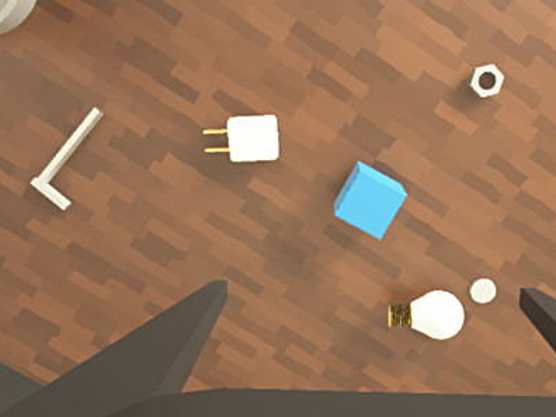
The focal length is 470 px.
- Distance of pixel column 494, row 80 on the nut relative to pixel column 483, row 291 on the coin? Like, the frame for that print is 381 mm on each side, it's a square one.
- It's about 154 mm.
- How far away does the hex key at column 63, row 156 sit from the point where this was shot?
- 352 mm or so.
